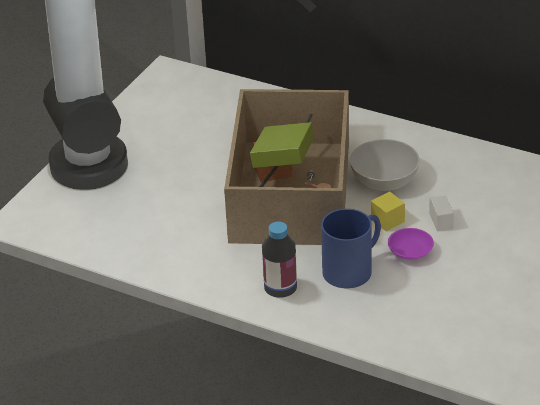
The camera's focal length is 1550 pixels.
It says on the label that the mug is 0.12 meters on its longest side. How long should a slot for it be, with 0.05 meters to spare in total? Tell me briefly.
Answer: It works out to 0.17 meters.
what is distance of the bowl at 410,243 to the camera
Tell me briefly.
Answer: The z-distance from the camera to the bowl at 410,243 is 2.43 meters.
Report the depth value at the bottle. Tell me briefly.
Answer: The depth of the bottle is 2.3 meters.
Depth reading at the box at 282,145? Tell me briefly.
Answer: The distance from the camera to the box at 282,145 is 2.46 meters.
